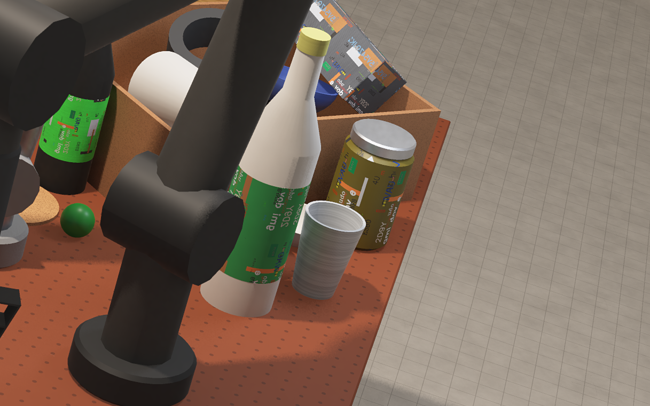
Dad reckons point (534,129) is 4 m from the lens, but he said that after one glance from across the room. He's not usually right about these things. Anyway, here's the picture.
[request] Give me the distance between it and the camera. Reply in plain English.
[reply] Along the camera's viewing axis, point (534,129) is 4.62 m out.
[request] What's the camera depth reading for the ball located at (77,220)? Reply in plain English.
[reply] The ball located at (77,220) is at a depth of 2.19 m.
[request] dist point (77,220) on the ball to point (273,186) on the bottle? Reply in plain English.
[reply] Measured point to point, point (77,220) on the ball and point (273,186) on the bottle are 0.23 m apart.
